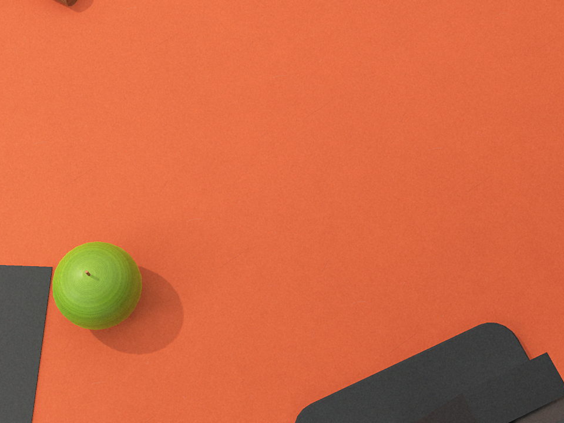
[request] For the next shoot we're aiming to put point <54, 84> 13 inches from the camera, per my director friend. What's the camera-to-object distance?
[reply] It's 33.3 inches away.
